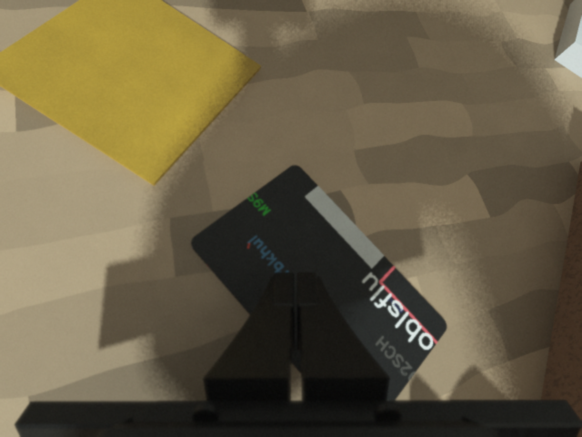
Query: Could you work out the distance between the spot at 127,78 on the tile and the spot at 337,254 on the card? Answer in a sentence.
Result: It's about 4.1 inches.
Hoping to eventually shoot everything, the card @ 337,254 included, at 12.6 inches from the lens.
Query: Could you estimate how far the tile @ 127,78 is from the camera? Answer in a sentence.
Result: It's roughly 5.8 inches from the lens.
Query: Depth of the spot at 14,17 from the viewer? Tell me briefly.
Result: 5.8 inches, roughly.
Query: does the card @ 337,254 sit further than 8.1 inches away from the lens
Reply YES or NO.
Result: NO
